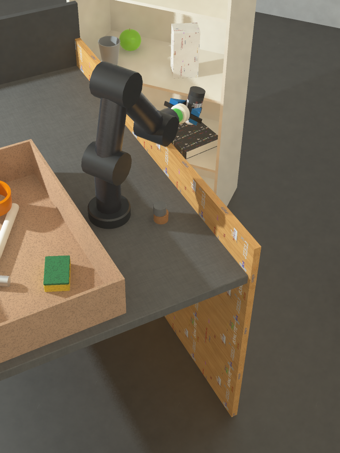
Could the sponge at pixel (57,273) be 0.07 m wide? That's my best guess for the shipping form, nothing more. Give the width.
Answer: 0.06 m
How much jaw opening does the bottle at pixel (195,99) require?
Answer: 0.05 m
